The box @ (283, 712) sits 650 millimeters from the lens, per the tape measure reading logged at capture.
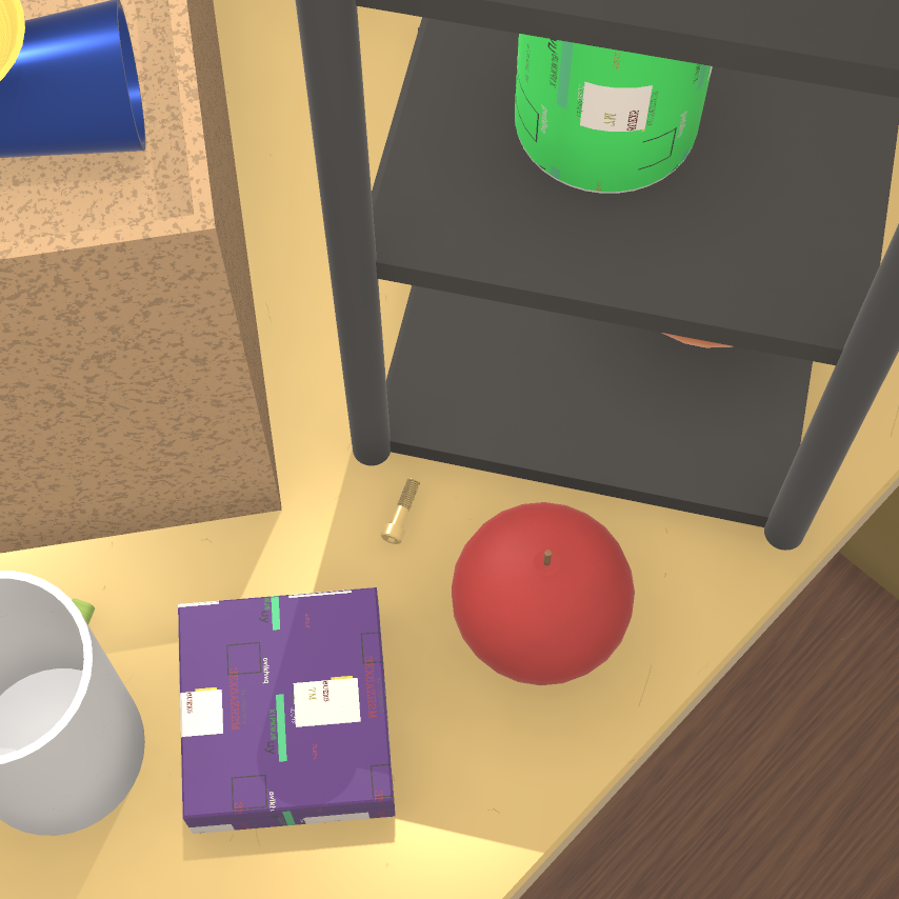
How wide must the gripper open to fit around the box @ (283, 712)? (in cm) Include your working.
Depth ≈ 65.0 cm (given)
Opposite edges: (180, 718), (386, 702)
Apparent span = sqrt((386 - 180)^2 + (718 - 702)^2) = 207 px
Focal length ≈ 1650 px
Real span = depth * apparent span / focal length = 65.0 * 207 / 1650 = 8.2 cm
